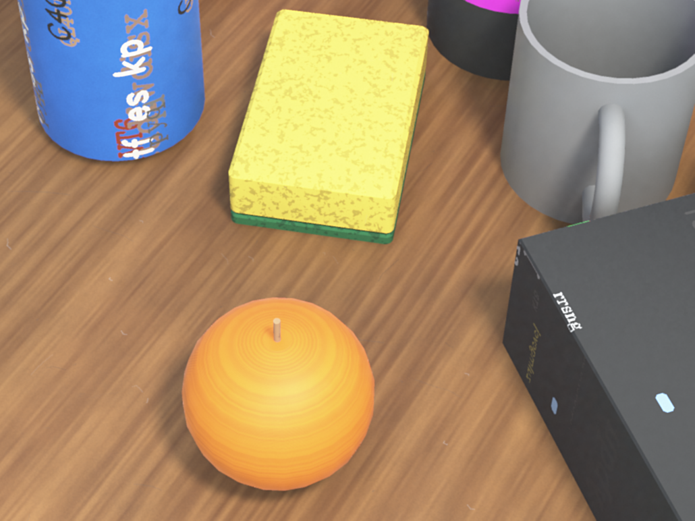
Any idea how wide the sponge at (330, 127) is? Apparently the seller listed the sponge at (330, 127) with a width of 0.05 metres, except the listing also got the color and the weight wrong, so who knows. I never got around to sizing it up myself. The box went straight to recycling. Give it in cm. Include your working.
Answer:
Distance ≈ 65.1 cm
Opposite edges: (248, 108), (412, 141)
Size in pixels = sqrt((412 - 248)^2 + (141 - 108)^2) = 167 px
Focal length ≈ 1560 px
Actual size = distance * size in pixels / focal length = 65.1 * 167 / 1560 = 7.0 cm
